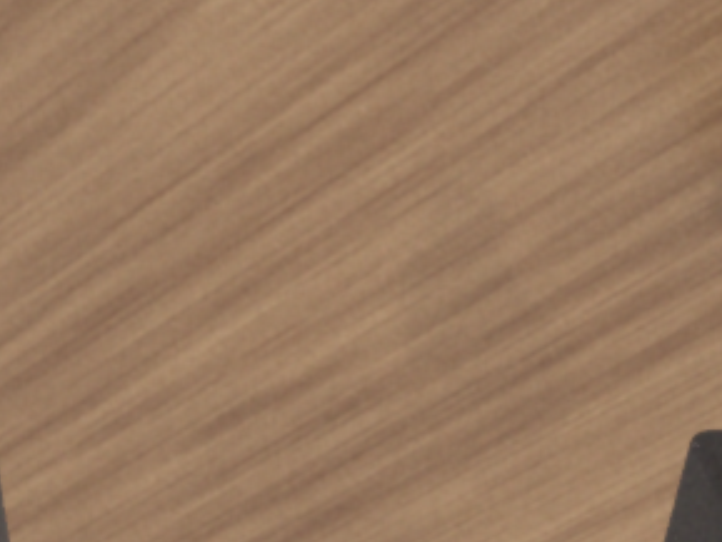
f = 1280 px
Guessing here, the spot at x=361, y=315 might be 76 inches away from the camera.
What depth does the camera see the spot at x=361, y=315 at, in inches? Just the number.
9
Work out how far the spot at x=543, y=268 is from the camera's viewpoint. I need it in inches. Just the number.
9
